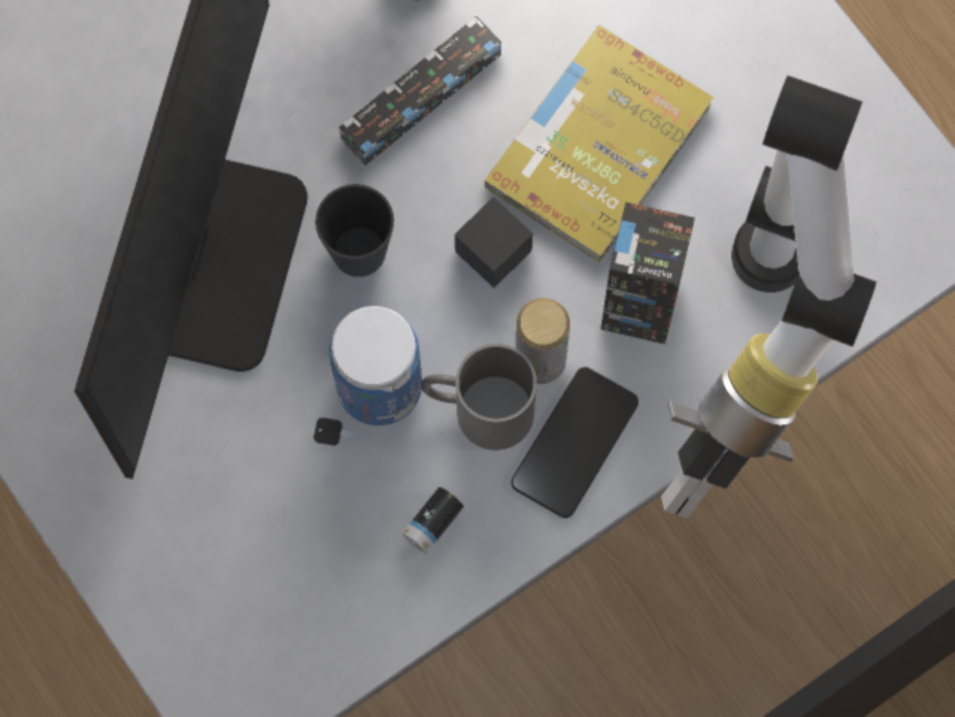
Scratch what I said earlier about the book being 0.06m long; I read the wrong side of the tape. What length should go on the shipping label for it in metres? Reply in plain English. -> It's 0.22m long.
